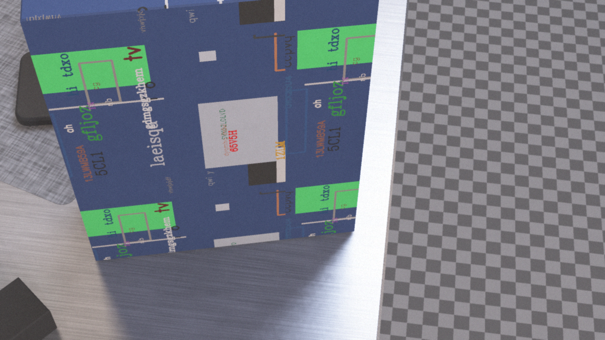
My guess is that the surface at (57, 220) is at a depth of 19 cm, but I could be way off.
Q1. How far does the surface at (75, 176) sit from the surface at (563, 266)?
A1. 97.3 cm or so.

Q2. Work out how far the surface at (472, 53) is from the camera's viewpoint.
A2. Roughly 159.6 cm.

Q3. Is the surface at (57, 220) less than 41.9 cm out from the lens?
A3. No.

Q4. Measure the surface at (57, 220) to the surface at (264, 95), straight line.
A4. Around 20.1 cm, point to point.

